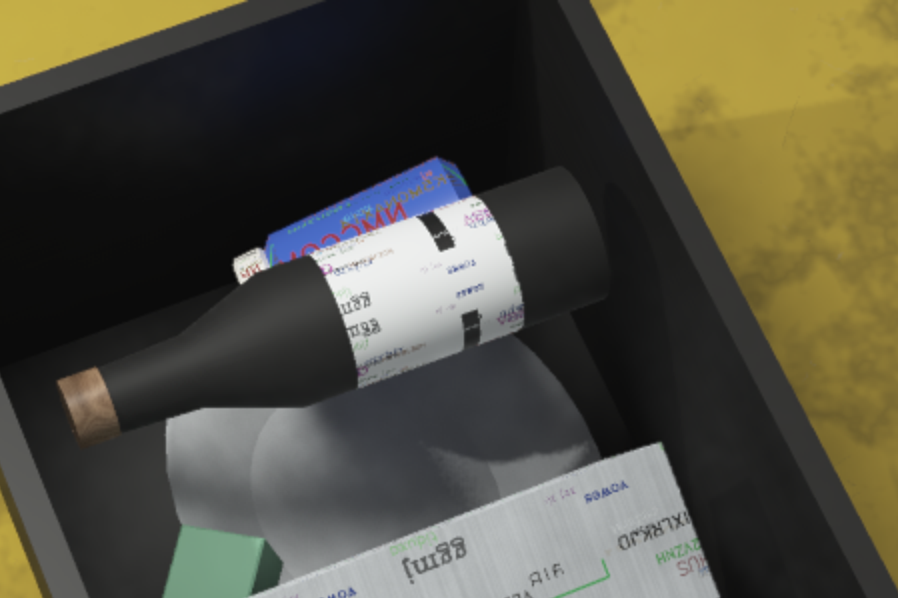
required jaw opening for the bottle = 6 centimeters
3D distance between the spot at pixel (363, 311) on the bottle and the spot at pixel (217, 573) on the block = 13 centimeters
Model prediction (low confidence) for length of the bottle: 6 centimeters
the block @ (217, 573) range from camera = 114 centimeters
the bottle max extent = 23 centimeters
